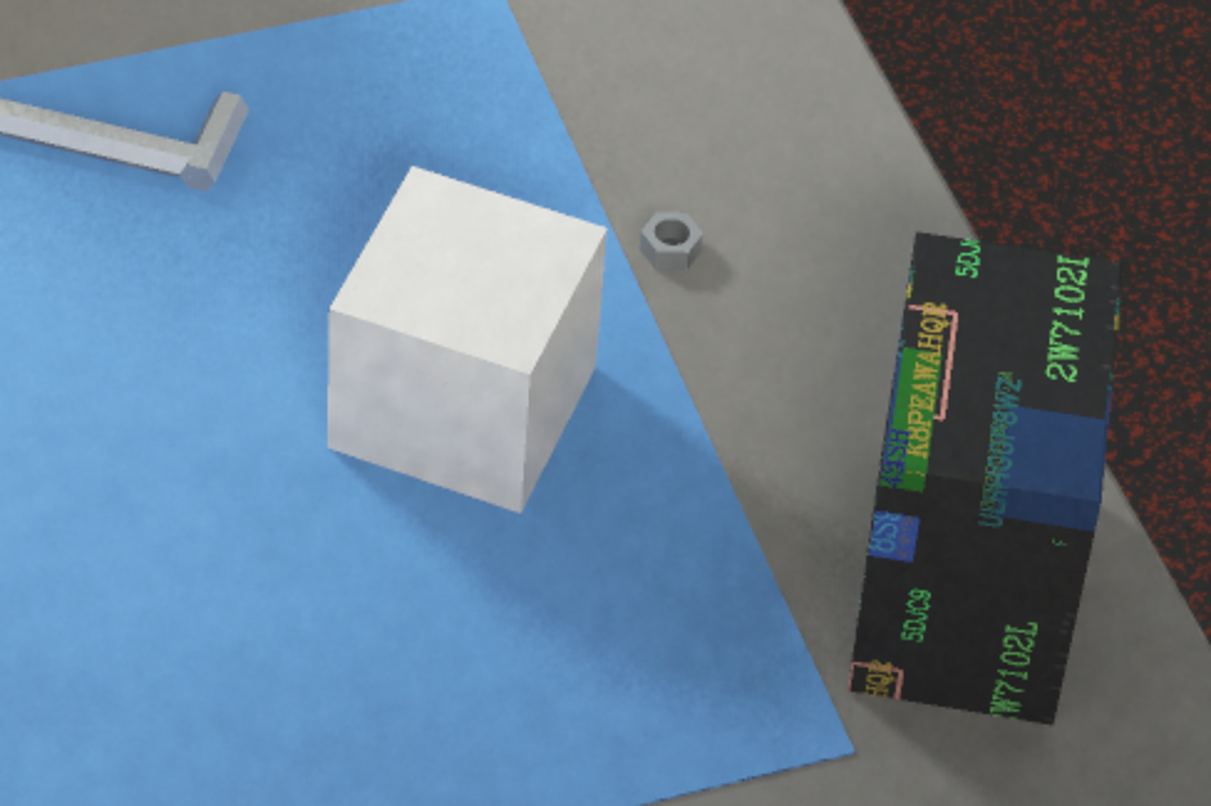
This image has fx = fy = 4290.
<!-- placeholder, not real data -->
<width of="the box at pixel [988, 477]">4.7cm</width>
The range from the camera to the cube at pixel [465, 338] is 93.9cm.
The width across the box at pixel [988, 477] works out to 4.5cm.
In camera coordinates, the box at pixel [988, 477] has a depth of 87.6cm.
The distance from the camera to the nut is 102.6cm.
